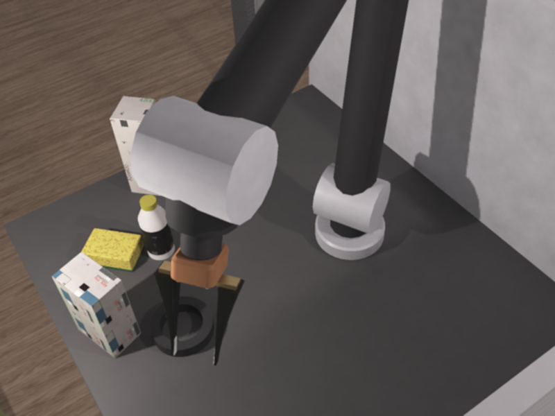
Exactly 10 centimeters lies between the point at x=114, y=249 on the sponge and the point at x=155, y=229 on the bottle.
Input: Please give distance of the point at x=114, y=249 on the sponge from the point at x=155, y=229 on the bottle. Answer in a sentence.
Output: The Euclidean distance from the point at x=114, y=249 on the sponge to the point at x=155, y=229 on the bottle measures 10 centimeters.
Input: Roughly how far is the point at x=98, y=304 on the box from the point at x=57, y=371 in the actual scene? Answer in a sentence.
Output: The vector from the point at x=98, y=304 on the box to the point at x=57, y=371 has a length of 116.2 centimeters.
